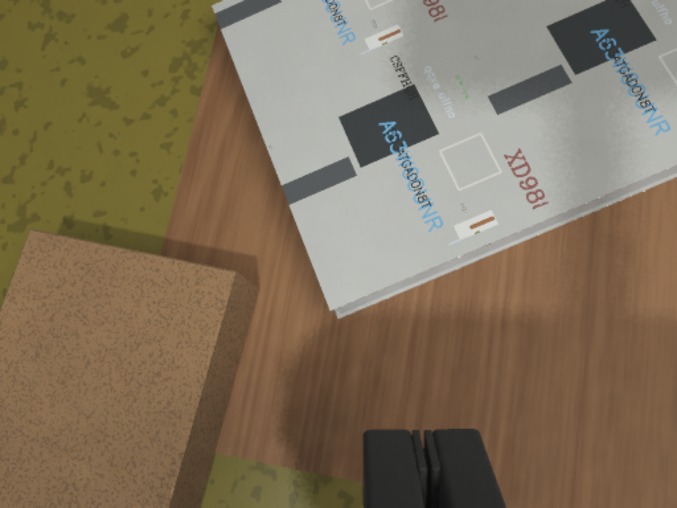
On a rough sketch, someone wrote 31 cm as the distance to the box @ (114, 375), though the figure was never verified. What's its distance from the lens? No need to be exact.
26 cm

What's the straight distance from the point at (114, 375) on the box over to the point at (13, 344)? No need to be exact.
5 cm

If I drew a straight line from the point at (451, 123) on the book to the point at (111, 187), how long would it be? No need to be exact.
17 cm

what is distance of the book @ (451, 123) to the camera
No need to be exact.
28 cm

